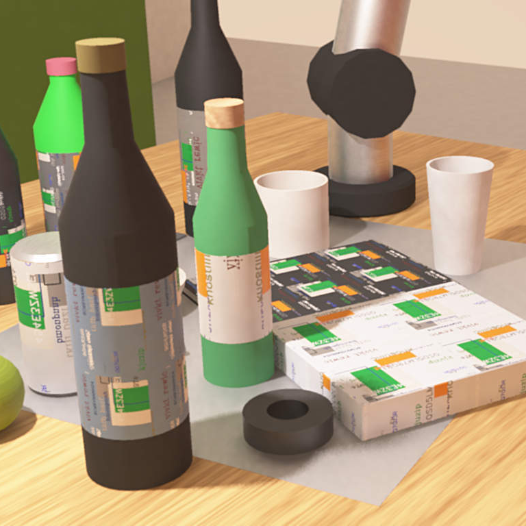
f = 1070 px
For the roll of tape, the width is 67 mm.
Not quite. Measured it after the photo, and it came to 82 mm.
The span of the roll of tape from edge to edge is 82 mm.
